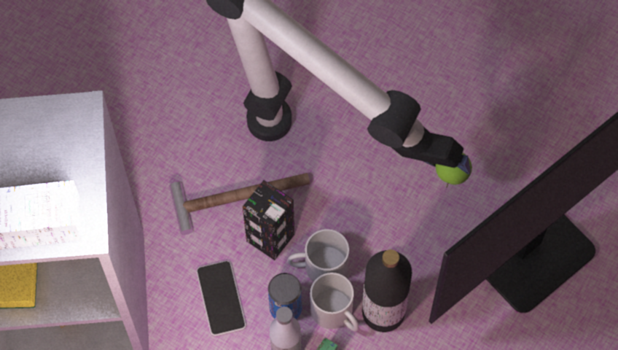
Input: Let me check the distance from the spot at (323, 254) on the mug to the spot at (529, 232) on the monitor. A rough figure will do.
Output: As the crow flies, the spot at (323, 254) on the mug to the spot at (529, 232) on the monitor is 0.4m.
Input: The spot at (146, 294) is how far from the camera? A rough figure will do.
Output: The z-distance from the camera to the spot at (146, 294) is 3m.
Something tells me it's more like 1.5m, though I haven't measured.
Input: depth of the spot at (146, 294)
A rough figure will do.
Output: The camera is separated from the spot at (146, 294) by 3m.
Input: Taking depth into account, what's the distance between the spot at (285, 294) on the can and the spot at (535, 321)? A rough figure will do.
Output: The straight-line distance between the spot at (285, 294) on the can and the spot at (535, 321) is 0.5m.
